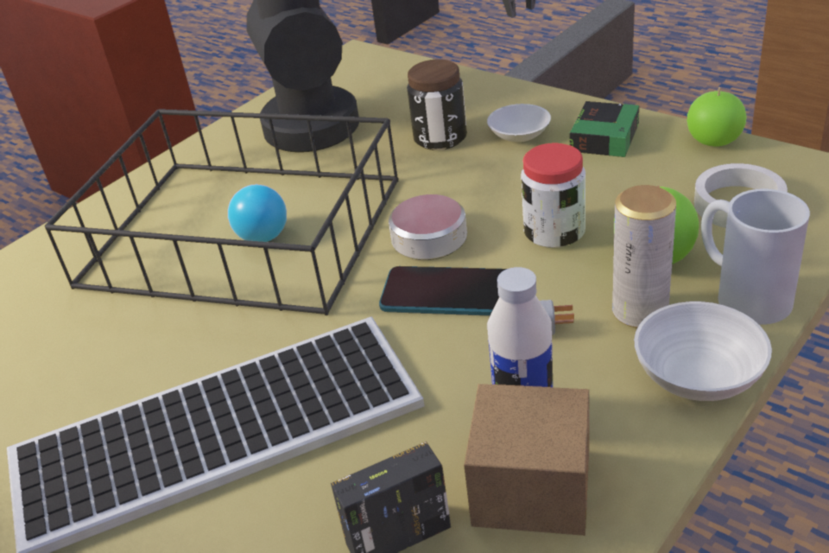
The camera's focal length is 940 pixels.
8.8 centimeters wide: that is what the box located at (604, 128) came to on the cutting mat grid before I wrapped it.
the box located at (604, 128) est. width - 8.8 centimeters
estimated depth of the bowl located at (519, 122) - 143.5 centimeters
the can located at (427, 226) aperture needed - 9.7 centimeters
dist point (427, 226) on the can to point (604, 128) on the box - 33.6 centimeters
